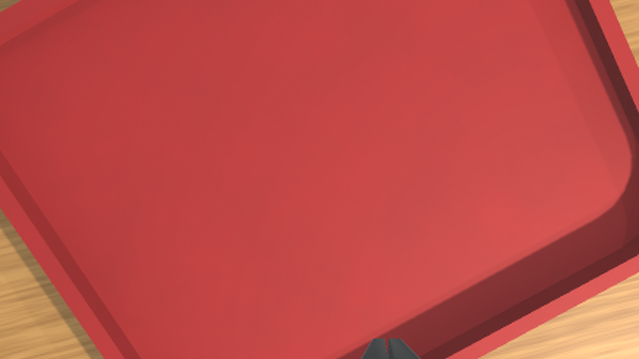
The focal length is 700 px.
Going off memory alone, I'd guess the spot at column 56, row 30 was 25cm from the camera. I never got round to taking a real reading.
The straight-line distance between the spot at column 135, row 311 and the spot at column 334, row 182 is 11cm.
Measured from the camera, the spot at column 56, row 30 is 30cm away.
